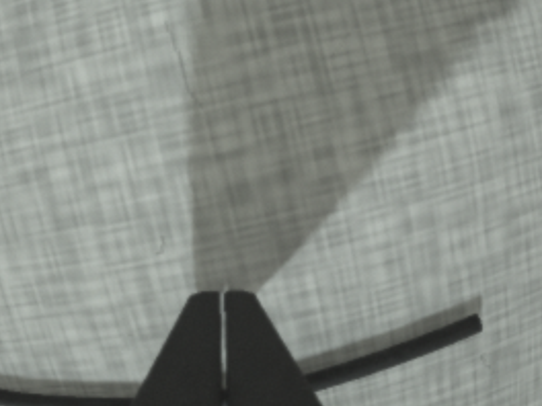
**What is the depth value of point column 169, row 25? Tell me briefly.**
About 9.8cm.

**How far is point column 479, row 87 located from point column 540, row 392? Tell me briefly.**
Estimated: 8.7cm.

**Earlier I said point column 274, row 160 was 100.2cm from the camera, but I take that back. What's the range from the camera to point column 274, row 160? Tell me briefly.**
Maybe 10.5cm.

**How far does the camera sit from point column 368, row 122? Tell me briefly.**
It's 10.4cm away.

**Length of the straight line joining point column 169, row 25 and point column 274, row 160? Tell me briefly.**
Around 3.6cm.

